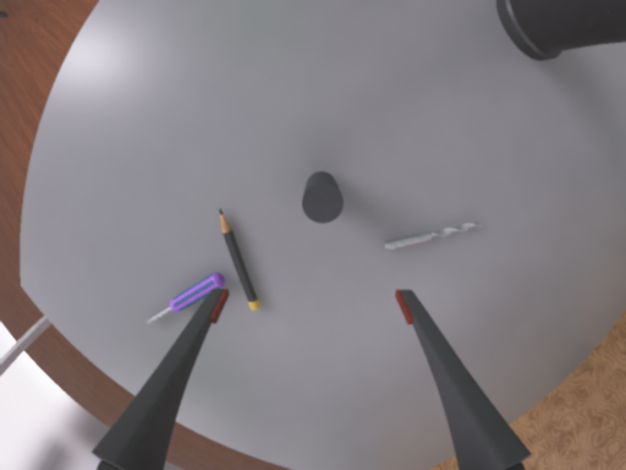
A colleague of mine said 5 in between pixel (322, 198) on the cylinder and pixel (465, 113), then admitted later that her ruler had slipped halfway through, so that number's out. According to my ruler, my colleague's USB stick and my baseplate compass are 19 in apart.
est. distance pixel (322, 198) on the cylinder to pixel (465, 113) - 6 in
